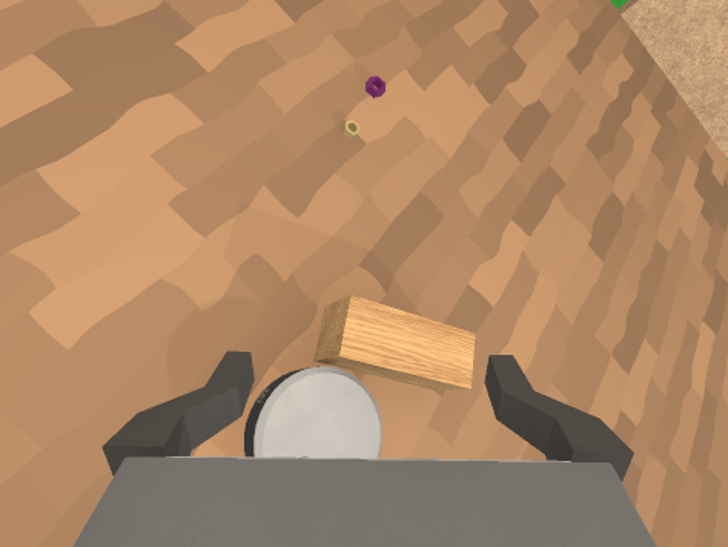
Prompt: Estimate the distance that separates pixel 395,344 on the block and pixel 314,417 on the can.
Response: 2.8 inches

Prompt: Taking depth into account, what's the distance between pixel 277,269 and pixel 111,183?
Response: 4.7 inches

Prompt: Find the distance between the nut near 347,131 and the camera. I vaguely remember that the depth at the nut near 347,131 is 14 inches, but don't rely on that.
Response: 14.7 inches

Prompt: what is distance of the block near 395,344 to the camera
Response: 11.8 inches

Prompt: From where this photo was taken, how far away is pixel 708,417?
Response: 20.6 inches

